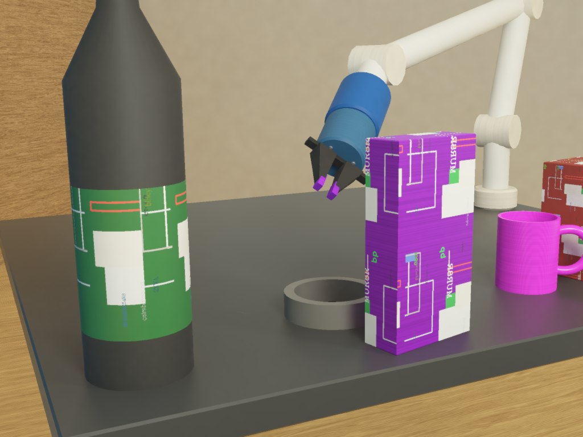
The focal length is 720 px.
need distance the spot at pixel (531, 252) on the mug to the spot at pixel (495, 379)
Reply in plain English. Estimated: 67.8 inches.
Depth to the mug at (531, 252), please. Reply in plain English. About 29.6 inches.
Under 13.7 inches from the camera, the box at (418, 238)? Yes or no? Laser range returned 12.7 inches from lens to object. Yes
